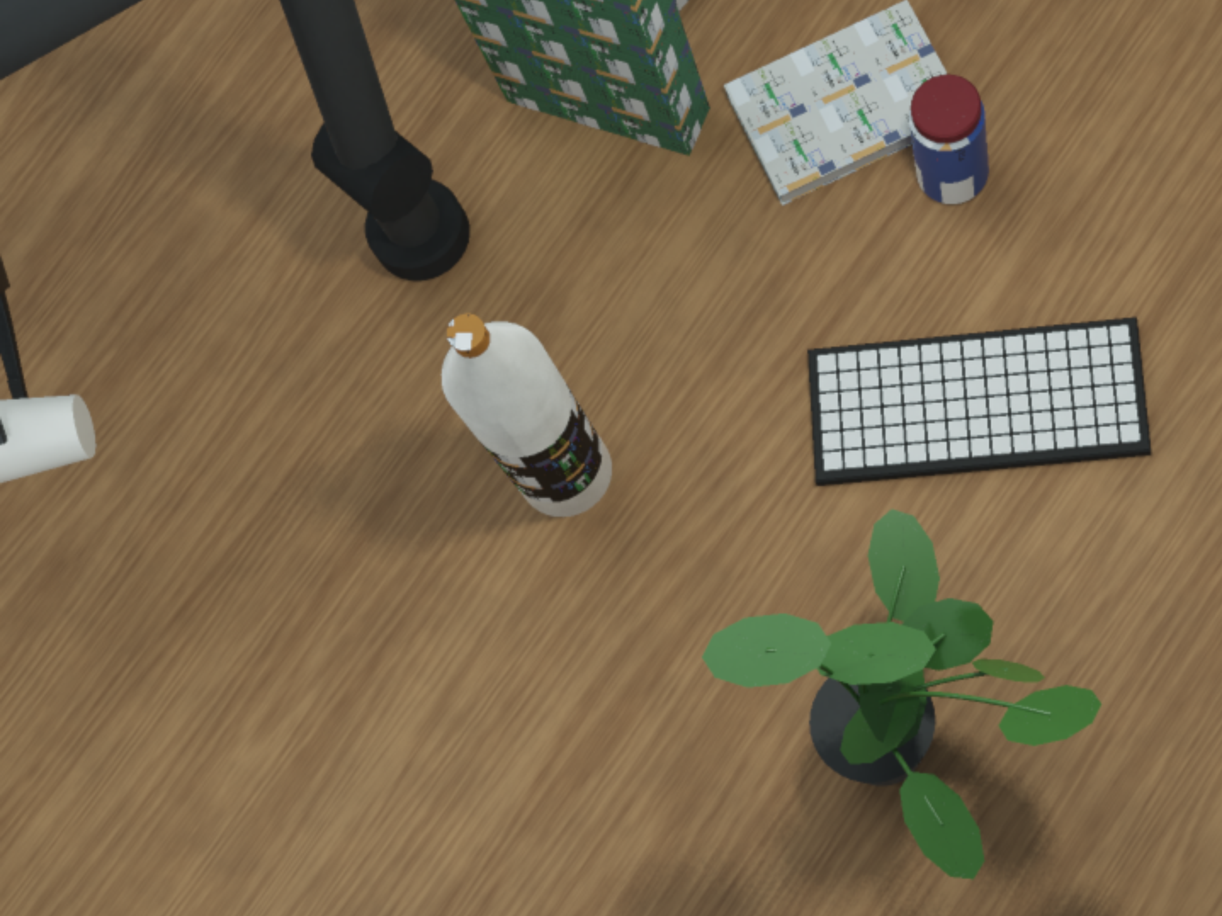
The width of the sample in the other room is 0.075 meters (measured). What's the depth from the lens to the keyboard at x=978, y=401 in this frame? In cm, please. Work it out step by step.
Physical size ≈ 13.0 cm
Opposite edges: (970, 333), (983, 470)
Apparent size = sqrt((983 - 970)^2 + (470 - 333)^2) = 138 px
Focal length ≈ 1940 px
Distance from the camera = focal length * physical size / apparent size = 1940 * 13.0 / 138 = 182.8 cm
